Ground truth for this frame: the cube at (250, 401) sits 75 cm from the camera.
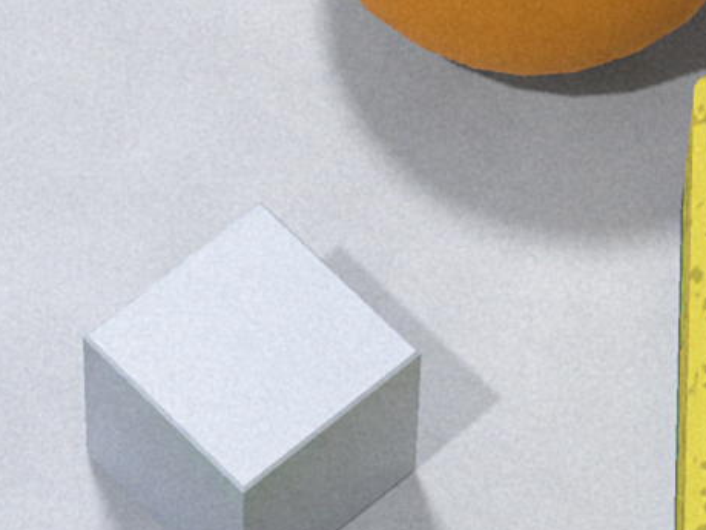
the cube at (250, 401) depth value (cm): 75
